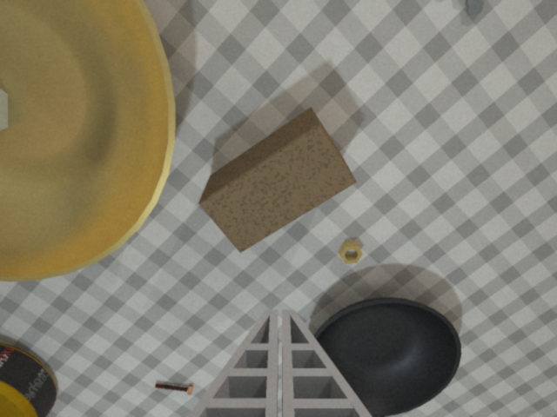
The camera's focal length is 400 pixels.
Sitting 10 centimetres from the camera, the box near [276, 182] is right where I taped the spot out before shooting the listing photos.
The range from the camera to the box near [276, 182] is 10 centimetres.
